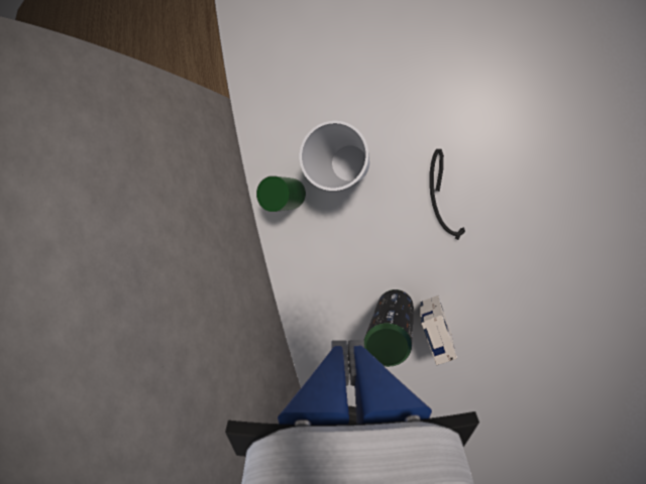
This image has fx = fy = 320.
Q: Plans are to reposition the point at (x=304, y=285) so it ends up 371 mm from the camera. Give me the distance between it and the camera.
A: Around 482 mm.
